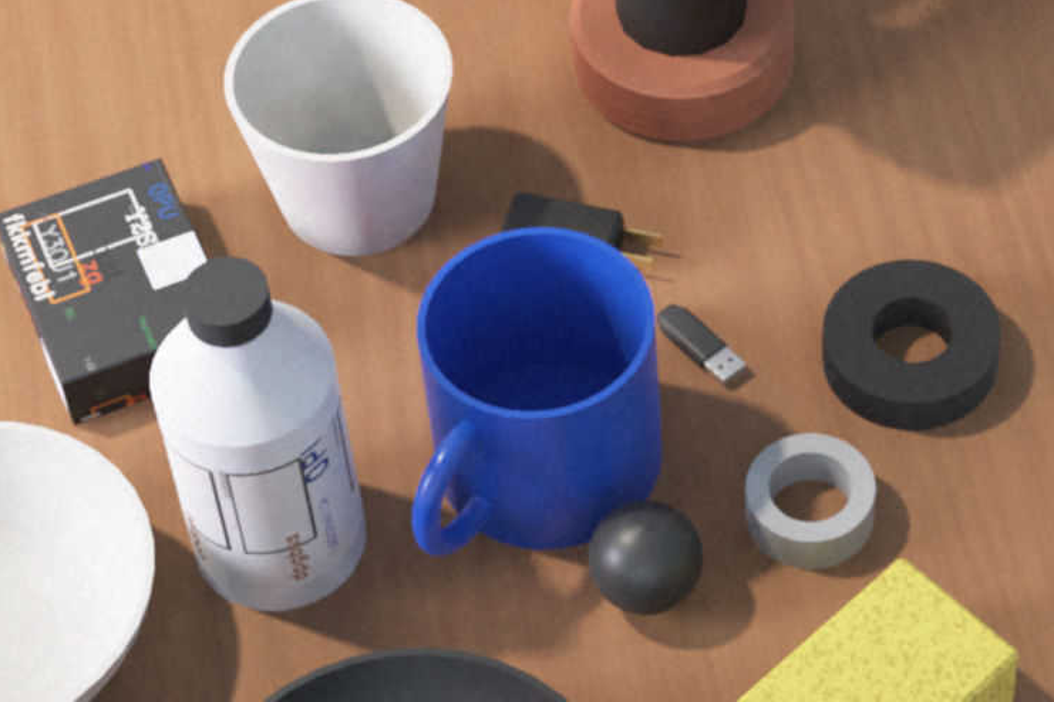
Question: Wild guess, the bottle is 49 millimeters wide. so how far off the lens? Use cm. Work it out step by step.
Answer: Physical size ~ 6.3 cm
Edge pixels: (169, 454), (343, 411)
Size in pixels = sqrt((343 - 169)**2 + (454 - 411)**2) = 179 px
Focal length ~ 3200 px
Distance = focal length * physical size / size in pixels = 3200 * 6.3 / 179 = 112.6 cm
